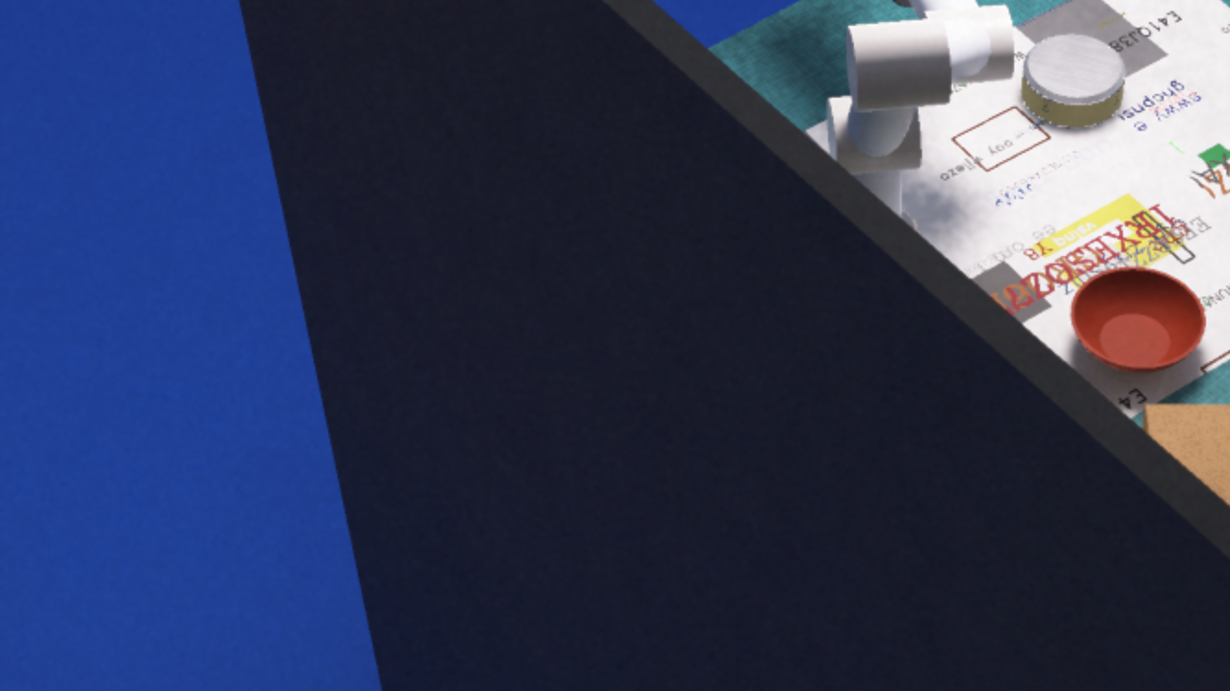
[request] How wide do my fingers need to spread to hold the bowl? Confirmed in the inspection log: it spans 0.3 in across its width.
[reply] That 0.3 in doesn't fit this picture. I'd estimate 0.3 feet.
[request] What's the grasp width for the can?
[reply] 0.3 feet.
